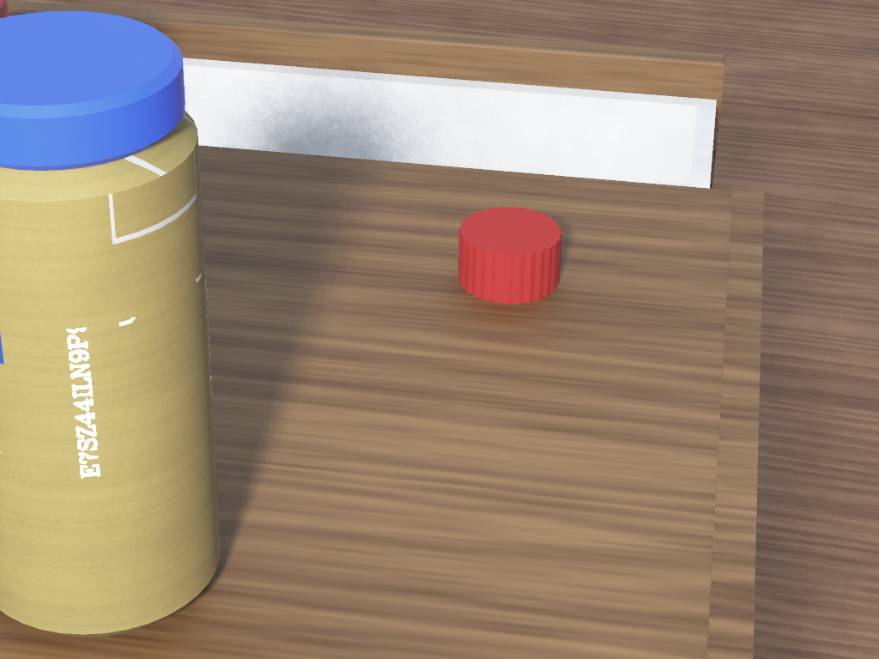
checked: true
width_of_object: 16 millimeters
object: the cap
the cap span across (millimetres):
16
